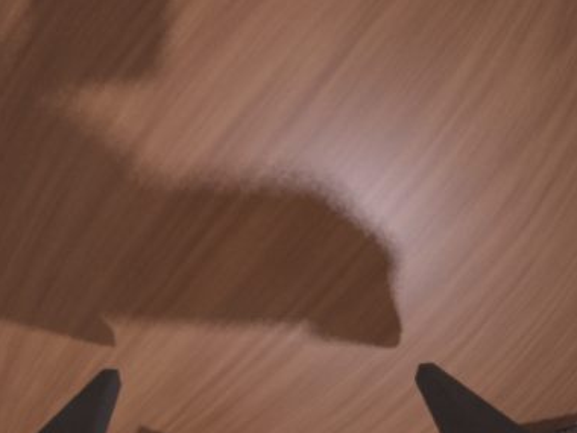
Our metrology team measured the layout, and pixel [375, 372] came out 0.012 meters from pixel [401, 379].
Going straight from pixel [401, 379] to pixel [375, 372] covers 0.012 meters.
